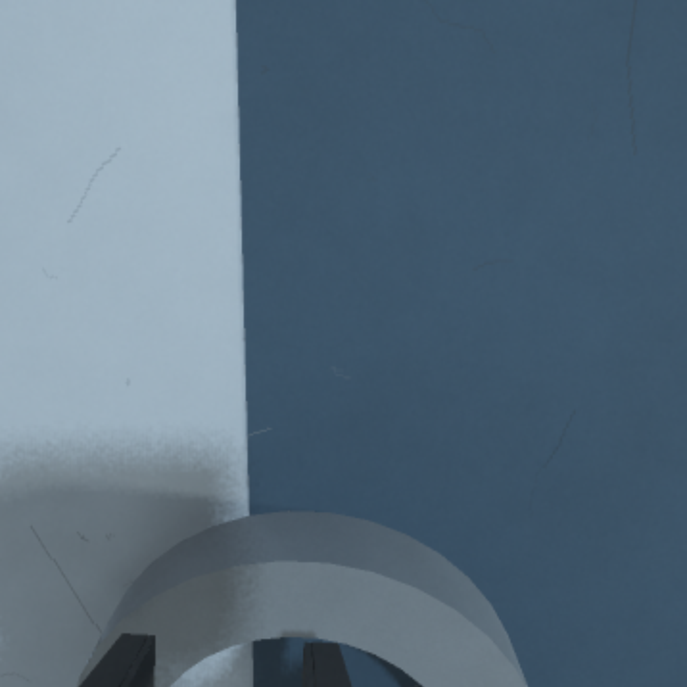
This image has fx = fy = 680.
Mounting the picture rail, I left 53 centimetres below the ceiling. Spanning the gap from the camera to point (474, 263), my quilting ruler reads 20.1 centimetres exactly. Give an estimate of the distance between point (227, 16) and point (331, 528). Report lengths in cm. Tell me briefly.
It comes to 14.6 centimetres.
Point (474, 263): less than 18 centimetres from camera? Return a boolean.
false
